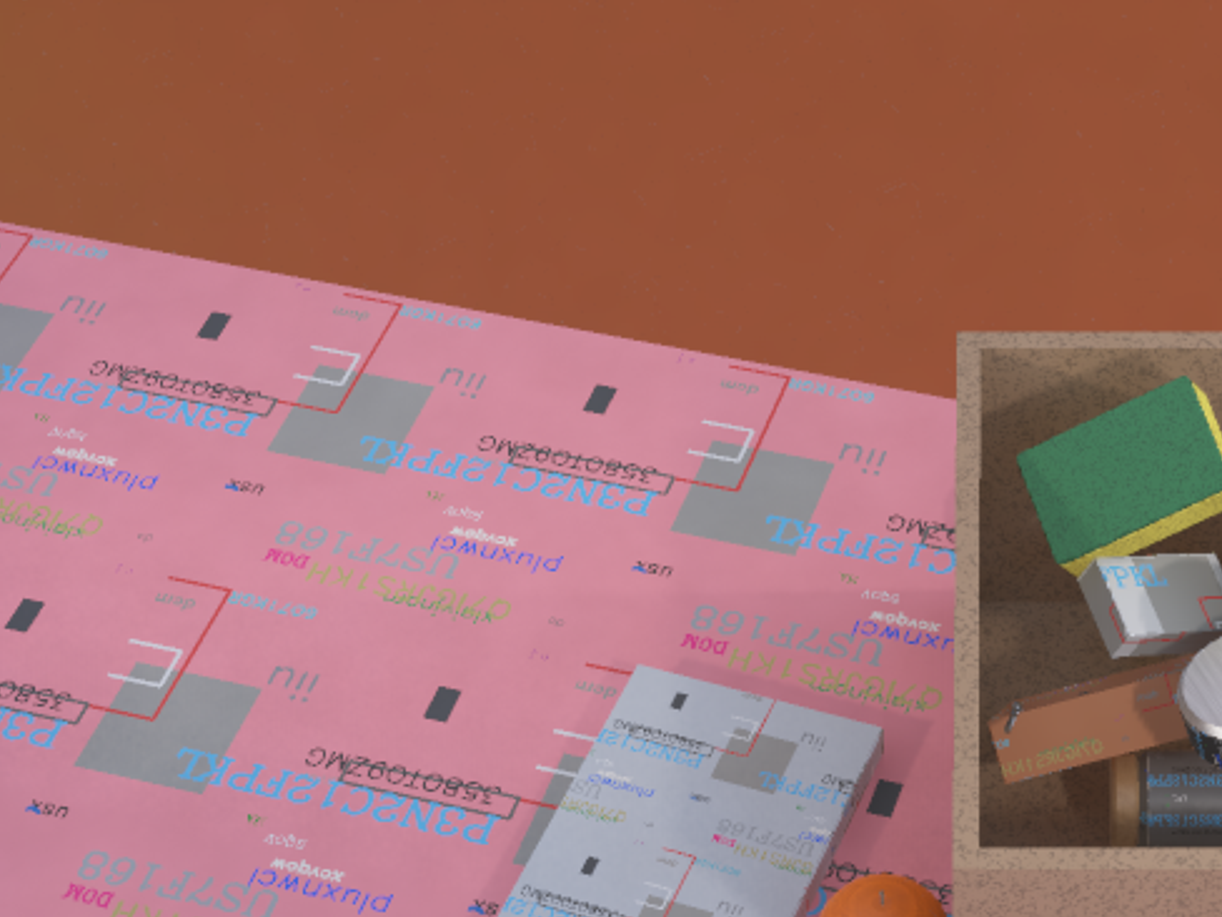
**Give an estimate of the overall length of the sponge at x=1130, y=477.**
0.11 metres

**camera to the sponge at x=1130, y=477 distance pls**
1.77 metres

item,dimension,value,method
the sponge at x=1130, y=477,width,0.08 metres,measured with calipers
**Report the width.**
0.08 metres

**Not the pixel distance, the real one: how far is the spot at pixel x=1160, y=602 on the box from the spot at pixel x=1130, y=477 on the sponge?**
0.08 metres

